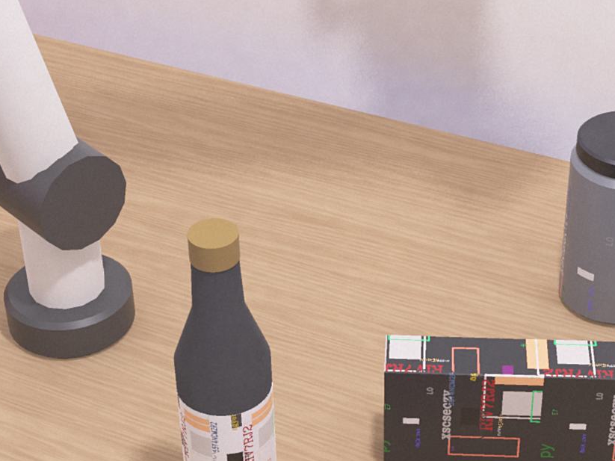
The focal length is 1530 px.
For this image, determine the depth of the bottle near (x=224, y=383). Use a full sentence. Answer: In camera coordinates, the bottle near (x=224, y=383) has a depth of 91.5 centimeters.
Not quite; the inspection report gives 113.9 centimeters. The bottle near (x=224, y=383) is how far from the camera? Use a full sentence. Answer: The range from the camera to the bottle near (x=224, y=383) is 113.9 centimeters.
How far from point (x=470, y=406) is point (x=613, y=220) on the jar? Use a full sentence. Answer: Taking depth into account, point (x=613, y=220) on the jar and point (x=470, y=406) are 24.7 centimeters apart.
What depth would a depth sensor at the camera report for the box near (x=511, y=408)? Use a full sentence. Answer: Along the camera's viewing axis, the box near (x=511, y=408) is 124.6 centimeters out.
